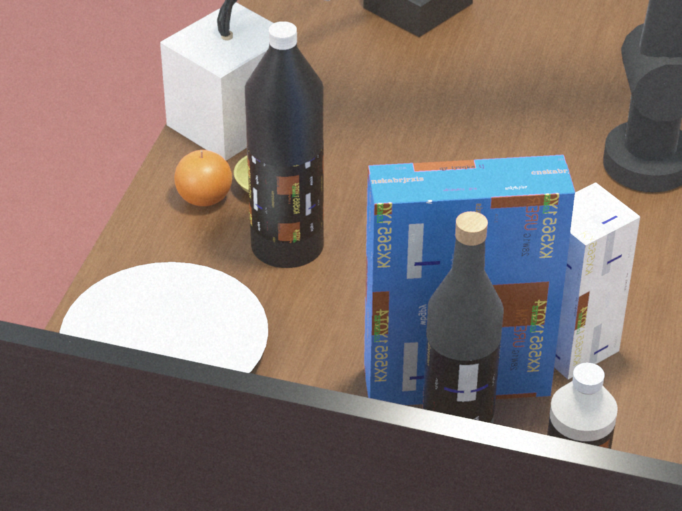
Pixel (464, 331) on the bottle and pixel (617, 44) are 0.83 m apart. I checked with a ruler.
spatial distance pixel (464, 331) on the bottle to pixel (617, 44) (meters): 0.83
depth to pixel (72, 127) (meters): 3.28
